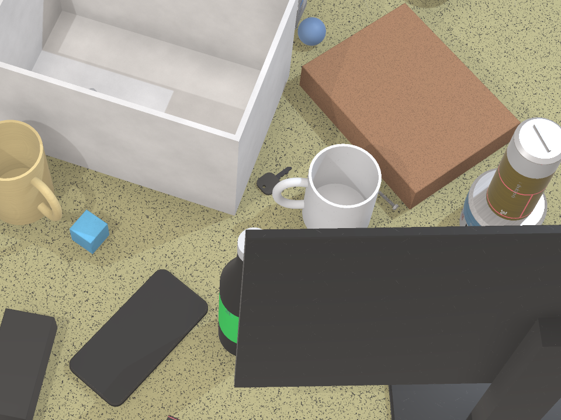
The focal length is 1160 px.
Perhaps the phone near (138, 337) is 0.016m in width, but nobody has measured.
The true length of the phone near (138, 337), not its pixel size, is 0.152m.
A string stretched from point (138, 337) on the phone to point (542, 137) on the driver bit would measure 0.464m.
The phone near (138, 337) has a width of 0.073m.
